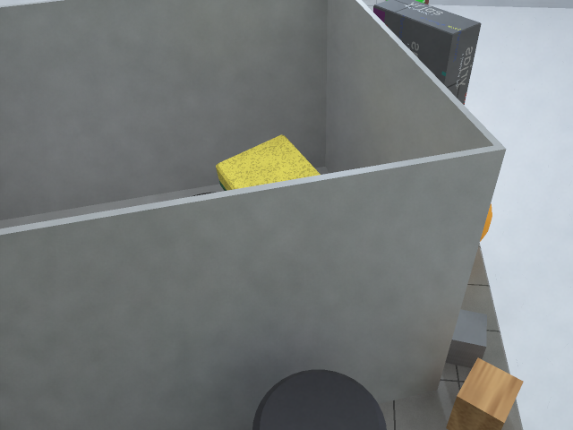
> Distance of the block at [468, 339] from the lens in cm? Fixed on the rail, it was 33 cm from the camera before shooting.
33cm
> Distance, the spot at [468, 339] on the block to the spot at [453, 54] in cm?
20cm
